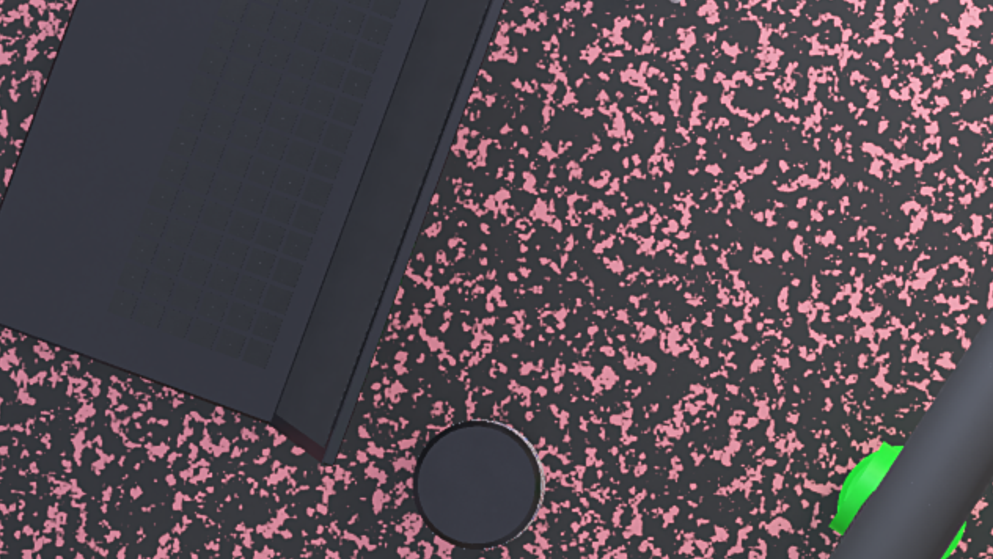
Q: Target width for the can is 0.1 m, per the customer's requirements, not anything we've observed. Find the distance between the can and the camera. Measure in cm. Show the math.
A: Physical span ~ 8.7 cm
Opposite edges: (413, 490), (544, 478)
Span in pixels = sqrt((544 - 413)**2 + (490 - 478)**2) = 132 px
Focal length ~ 4510 px
Distance from the camera = focal length * physical span / span in pixels = 4510 * 8.7 / 132 = 297.2 cm
